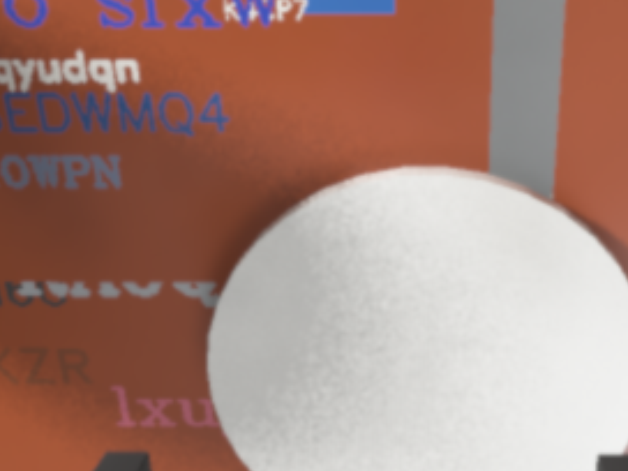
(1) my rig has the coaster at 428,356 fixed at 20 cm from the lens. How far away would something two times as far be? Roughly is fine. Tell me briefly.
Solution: It works out to 40 cm.
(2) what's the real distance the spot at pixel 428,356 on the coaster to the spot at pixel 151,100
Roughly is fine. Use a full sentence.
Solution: The straight-line distance between the spot at pixel 428,356 on the coaster and the spot at pixel 151,100 is 8 cm.
